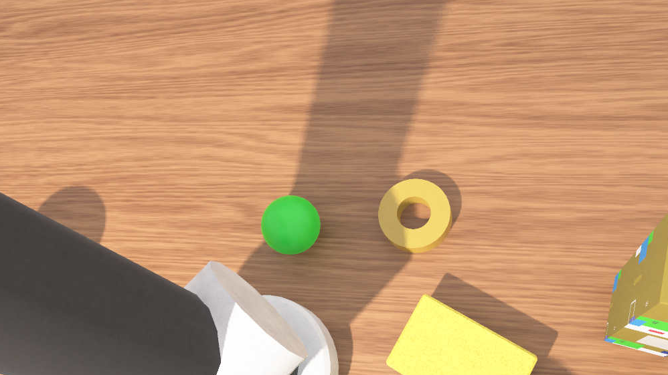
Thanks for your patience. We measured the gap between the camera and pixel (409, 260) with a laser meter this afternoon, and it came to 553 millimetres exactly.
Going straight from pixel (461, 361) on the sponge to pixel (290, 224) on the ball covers 189 millimetres.
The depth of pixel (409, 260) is 553 millimetres.
